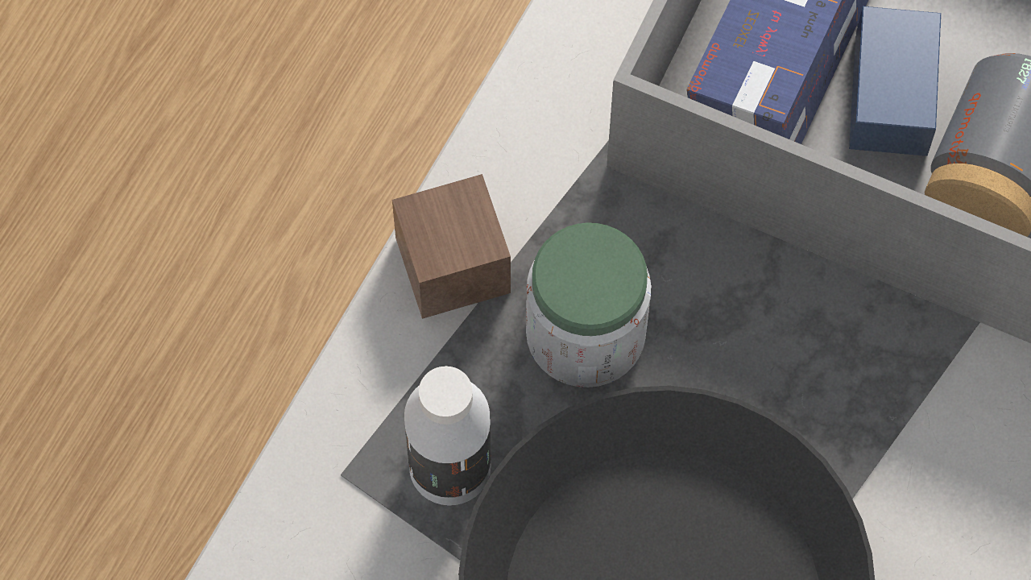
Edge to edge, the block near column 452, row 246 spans 0.06 m.
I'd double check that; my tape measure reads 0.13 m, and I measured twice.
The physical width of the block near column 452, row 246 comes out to 0.13 m.
